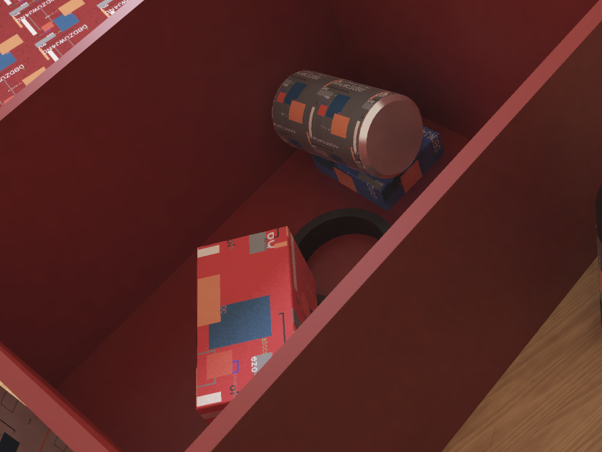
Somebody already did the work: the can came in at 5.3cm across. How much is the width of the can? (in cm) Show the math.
Real size ≈ 5.3 cm (your figure)
There's nothing to calculate: the width is 5.3 cm.
